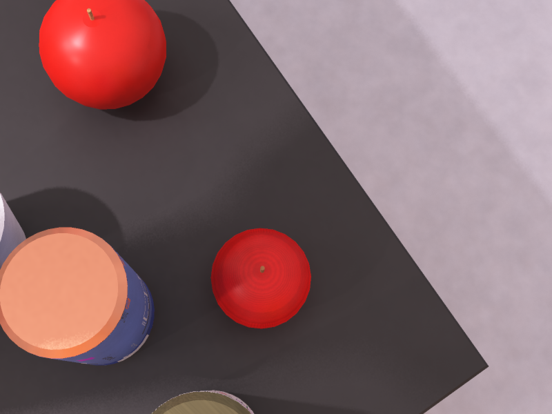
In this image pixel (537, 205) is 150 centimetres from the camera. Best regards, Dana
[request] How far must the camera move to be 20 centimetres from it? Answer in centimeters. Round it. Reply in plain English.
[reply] Going by the figure you gave, it's 130 centimetres.
